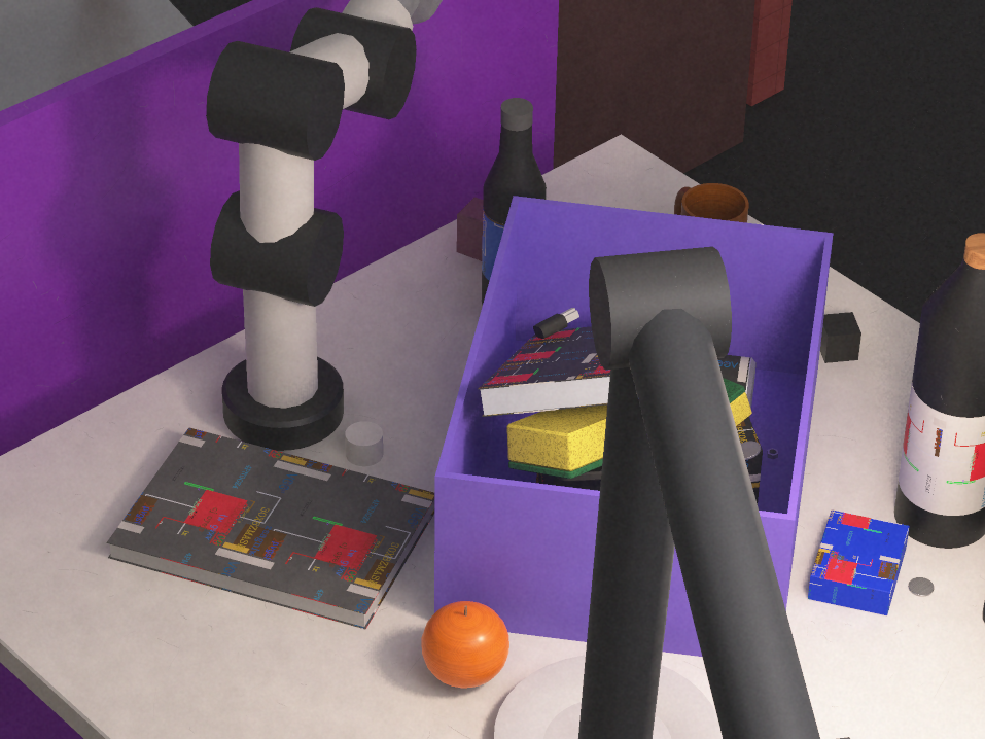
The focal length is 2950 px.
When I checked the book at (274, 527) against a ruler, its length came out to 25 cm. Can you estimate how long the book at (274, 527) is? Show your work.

True size = 25.0 cm (from the question)
So the length is 25.0 cm.
